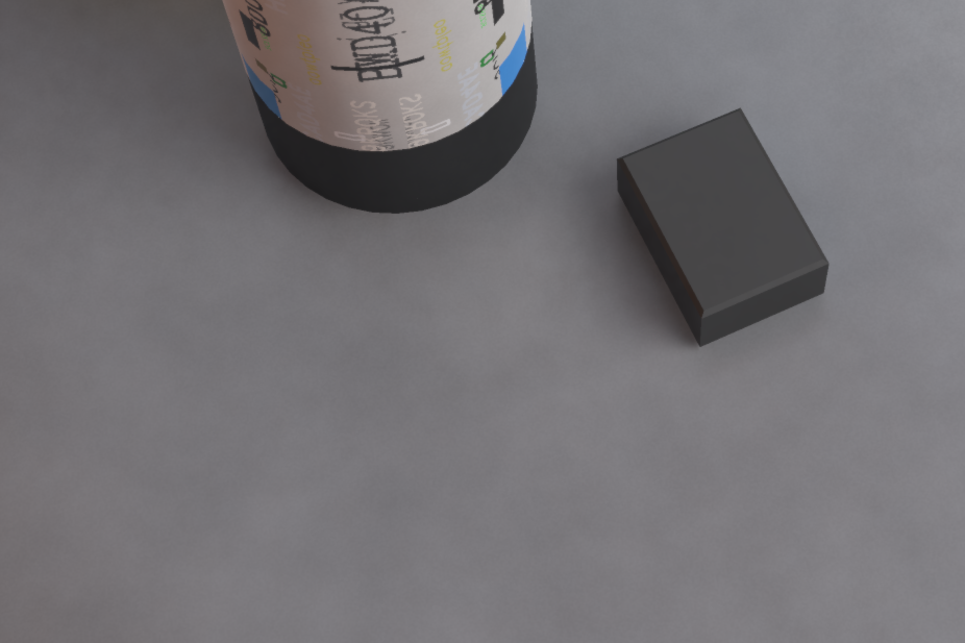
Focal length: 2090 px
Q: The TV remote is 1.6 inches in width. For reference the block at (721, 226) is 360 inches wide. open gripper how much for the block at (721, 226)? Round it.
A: About 2 inches, going by the photo. Is 360 inches a typo?
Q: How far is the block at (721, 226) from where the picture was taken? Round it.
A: ~24 inches
